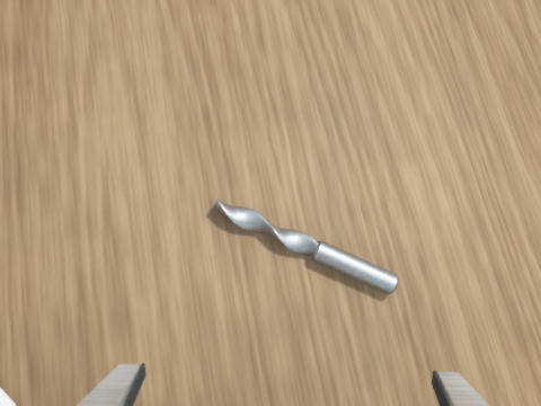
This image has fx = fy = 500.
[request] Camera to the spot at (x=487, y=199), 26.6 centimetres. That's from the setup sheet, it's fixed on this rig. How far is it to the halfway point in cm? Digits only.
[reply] 13.3
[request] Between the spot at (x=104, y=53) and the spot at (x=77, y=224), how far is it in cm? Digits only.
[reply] 9.1
